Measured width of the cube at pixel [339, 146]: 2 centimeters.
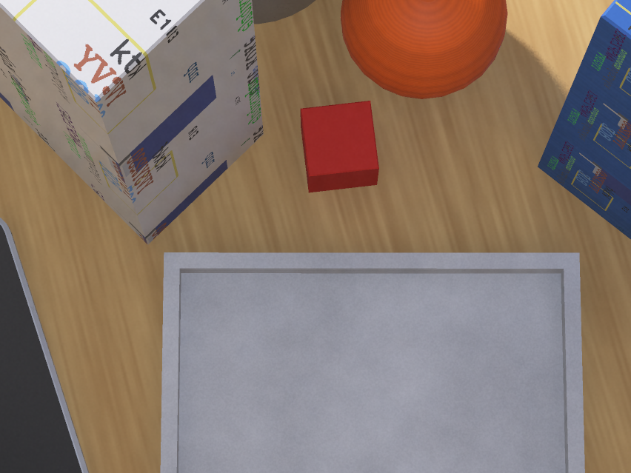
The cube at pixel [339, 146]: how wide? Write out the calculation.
True span = 2.0 cm, as given
Answer: 2.0 cm
